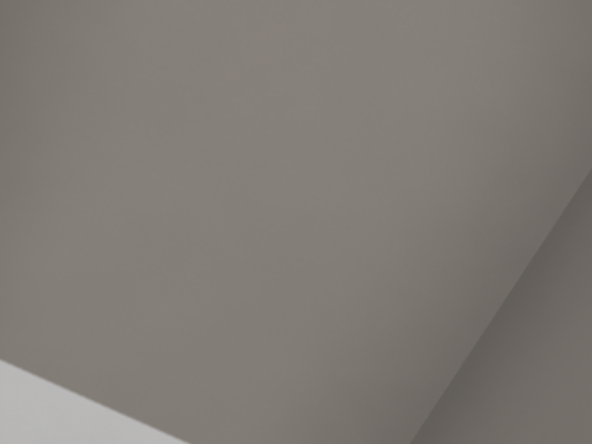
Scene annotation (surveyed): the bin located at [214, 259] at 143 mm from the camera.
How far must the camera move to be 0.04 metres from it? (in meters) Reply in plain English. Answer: That comes to 0.103 metres.
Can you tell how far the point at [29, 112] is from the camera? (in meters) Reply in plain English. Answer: That's 0.134 metres.
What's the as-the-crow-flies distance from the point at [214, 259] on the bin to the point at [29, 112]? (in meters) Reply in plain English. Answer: It comes to 0.044 metres.
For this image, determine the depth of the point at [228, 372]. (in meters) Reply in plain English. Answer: That's 0.149 metres.
